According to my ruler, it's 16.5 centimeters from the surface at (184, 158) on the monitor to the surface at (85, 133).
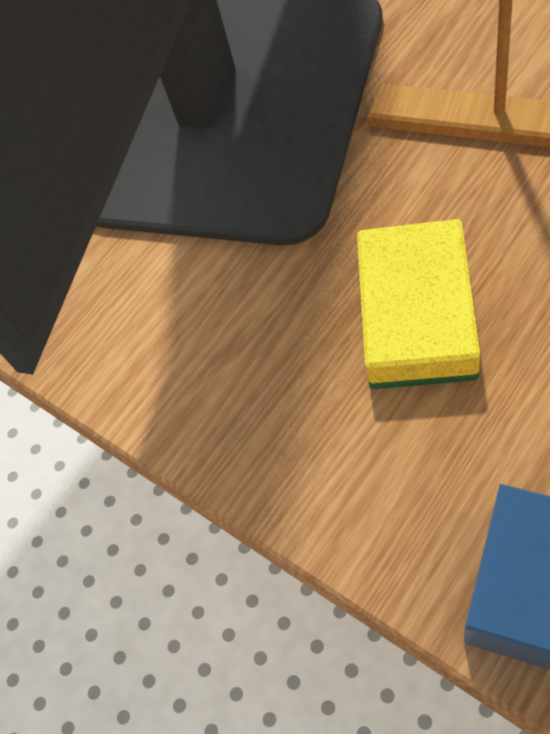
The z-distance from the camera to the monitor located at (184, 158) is 54.3 centimeters.
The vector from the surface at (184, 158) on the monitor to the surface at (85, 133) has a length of 16.5 centimeters.
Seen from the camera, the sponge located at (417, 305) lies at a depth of 44 centimeters.
